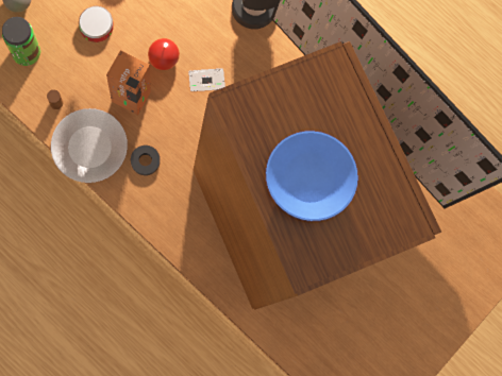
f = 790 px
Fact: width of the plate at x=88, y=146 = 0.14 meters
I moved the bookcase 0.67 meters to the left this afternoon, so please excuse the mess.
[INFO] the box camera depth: 1.36 meters
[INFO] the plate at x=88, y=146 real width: 0.14 meters
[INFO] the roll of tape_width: 0.05 meters
